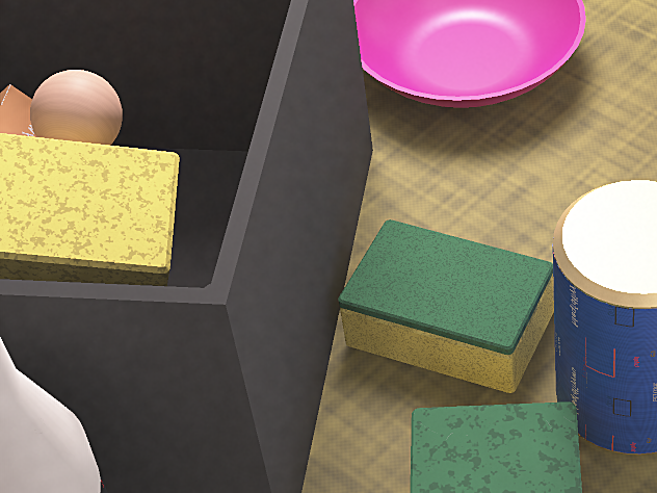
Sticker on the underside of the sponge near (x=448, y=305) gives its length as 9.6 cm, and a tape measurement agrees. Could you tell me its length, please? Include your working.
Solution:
Actual size = 9.6 cm (given)
So the length is 9.6 cm.
